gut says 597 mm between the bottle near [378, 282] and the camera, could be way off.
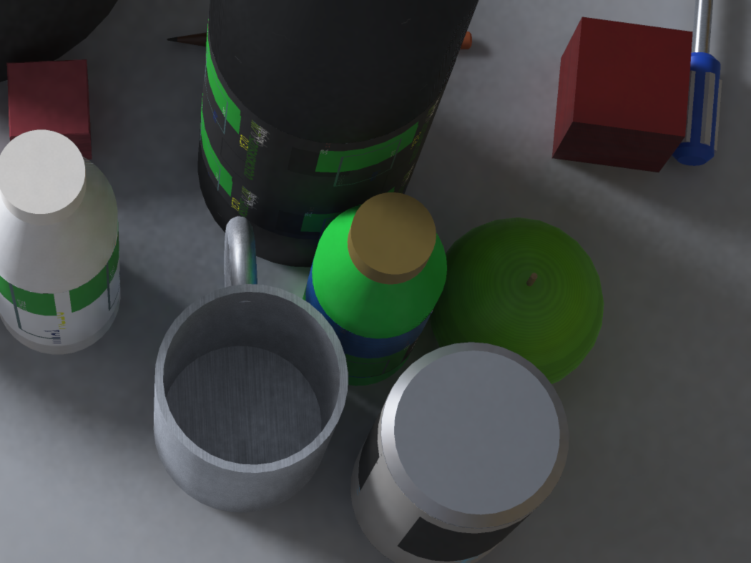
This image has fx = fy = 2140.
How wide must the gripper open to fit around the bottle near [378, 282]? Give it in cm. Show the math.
Distance ≈ 78.7 cm
Edge pixels: (324, 316), (444, 253)
Span in pixels = √((444 − 324)² + (316 − 253)²) = 136 px
Real span = distance × span in pixels ÷ focal length = 78.7 × 136 ÷ 2140 = 5.0 cm
